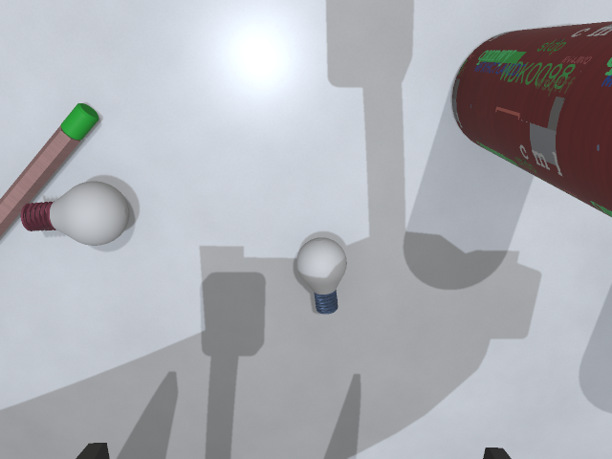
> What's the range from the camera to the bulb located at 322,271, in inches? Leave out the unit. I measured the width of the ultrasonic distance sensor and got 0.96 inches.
8.6
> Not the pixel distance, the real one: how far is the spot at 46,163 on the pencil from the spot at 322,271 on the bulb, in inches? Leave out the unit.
5.5
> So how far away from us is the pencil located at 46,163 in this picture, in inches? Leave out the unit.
8.5
